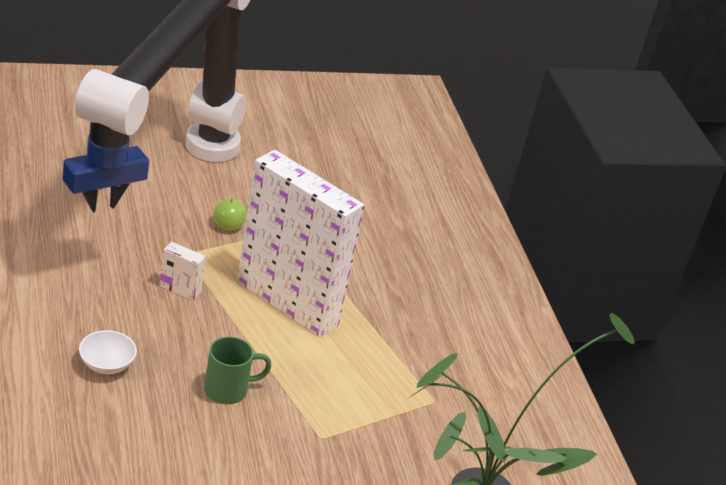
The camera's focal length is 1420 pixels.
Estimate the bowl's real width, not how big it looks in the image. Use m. 0.09 metres
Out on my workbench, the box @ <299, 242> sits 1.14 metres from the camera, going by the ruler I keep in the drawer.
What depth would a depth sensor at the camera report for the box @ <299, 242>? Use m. 1.14 metres
